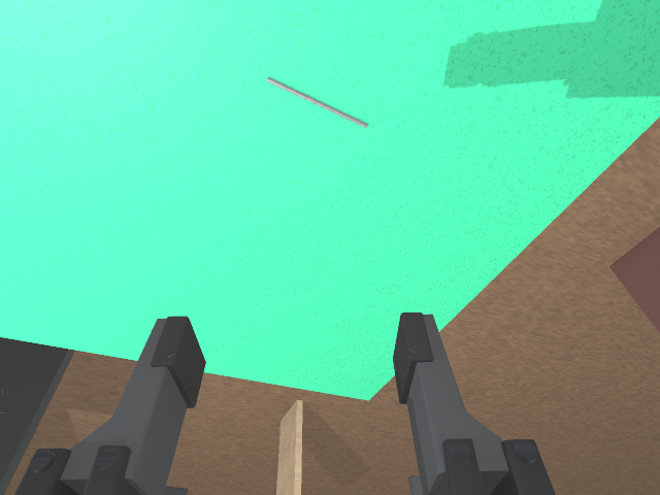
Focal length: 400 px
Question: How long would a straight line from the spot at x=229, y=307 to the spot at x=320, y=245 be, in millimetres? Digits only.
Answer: 144

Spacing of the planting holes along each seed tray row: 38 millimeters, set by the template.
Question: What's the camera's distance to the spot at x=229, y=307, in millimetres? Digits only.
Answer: 467

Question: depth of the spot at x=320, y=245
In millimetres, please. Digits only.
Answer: 404

